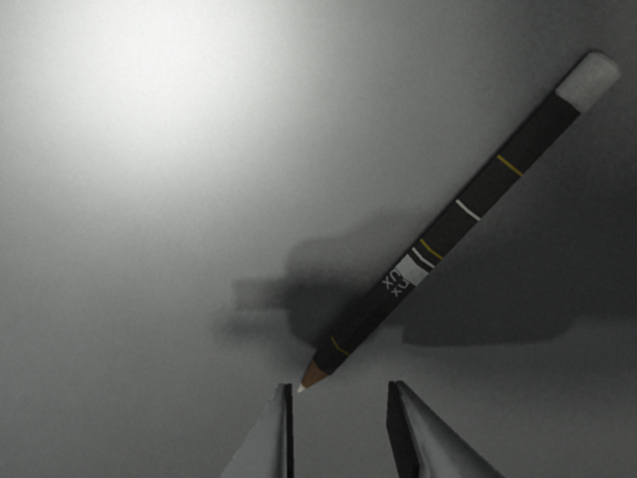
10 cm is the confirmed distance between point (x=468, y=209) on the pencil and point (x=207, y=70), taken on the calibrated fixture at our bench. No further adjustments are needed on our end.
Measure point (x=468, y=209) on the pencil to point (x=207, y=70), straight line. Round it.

10 cm

